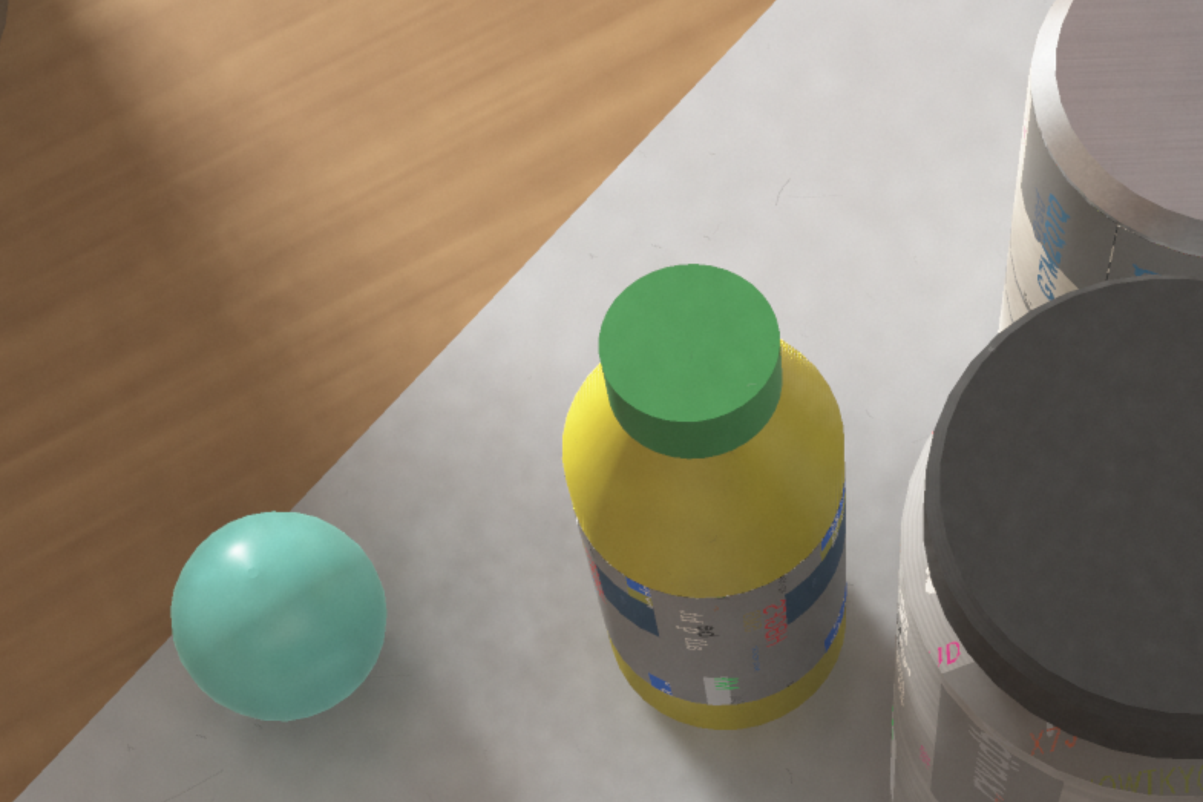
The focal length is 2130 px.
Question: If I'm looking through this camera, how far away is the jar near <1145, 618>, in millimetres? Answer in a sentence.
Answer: The distance from the camera to the jar near <1145, 618> is 298 millimetres.

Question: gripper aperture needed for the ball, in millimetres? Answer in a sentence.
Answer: Measured across, the ball comes to 41 millimetres.

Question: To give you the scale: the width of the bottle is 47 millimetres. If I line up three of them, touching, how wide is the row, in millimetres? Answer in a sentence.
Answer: That comes to 141 millimetres.

